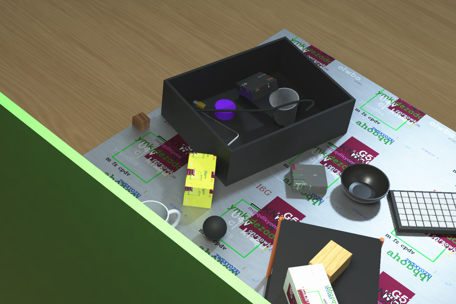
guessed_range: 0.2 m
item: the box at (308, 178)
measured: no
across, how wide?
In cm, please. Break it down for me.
Distance ≈ 217.0 cm
Edges: (290, 177), (326, 179)
Size in the image = √((326 - 290)² + (179 - 177)²) = 36 px
Focal length ≈ 870 px
Real size = distance · size in the image / focal length = 217.0 · 36 / 870 = 9.0 cm
